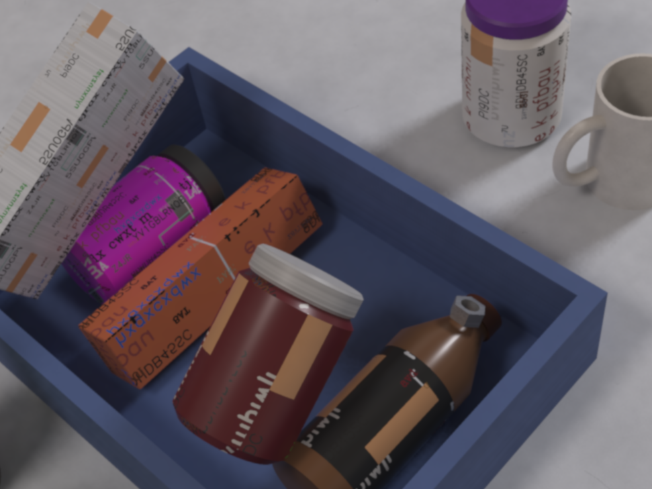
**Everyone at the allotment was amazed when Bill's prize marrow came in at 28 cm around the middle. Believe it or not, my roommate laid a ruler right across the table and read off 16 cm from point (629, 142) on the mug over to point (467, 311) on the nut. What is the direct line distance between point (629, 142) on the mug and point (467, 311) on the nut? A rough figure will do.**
It comes to 16 cm.

